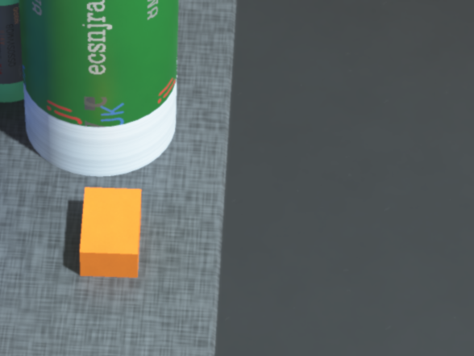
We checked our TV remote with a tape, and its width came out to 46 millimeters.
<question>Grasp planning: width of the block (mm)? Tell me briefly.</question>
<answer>About 32 millimeters across.</answer>
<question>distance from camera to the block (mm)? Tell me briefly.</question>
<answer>The camera is 1138 millimeters from the block.</answer>
